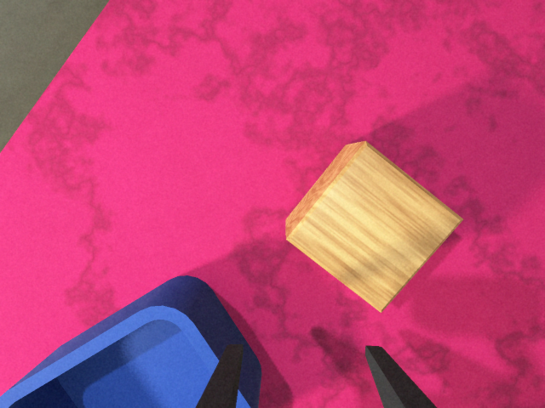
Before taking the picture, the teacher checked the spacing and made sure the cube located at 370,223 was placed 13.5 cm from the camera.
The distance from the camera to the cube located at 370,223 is 13.5 cm.
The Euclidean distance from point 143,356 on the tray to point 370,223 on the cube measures 14.2 cm.
